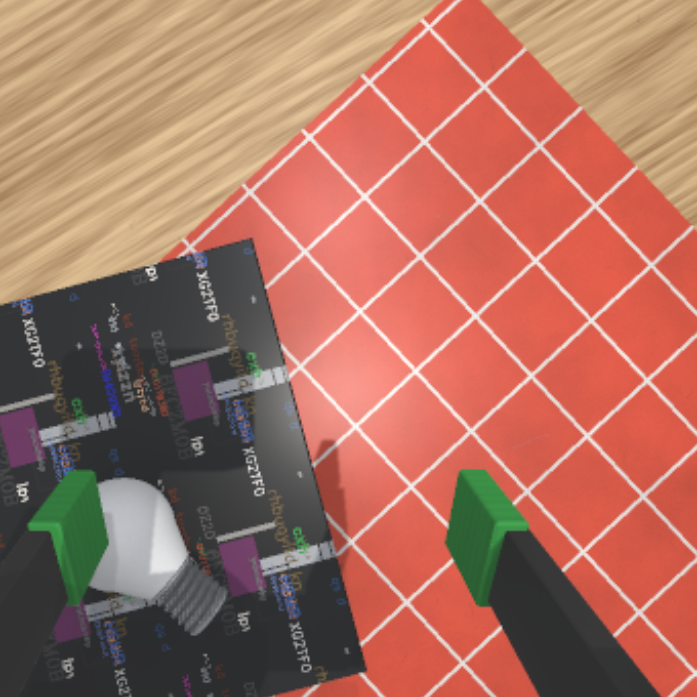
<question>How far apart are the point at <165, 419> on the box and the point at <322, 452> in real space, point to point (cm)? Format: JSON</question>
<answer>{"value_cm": 7.4}</answer>
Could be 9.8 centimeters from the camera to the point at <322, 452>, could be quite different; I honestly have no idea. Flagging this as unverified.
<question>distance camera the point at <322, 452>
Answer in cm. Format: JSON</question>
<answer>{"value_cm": 19}</answer>
